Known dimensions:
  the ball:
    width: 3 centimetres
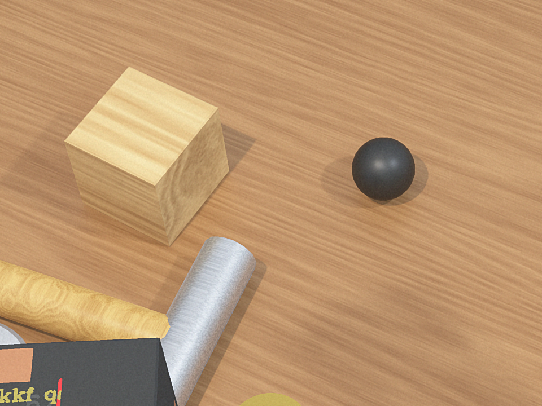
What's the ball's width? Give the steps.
Real span = 3.0 cm (as stated)
There's nothing to calculate: the width is 3.0 cm.
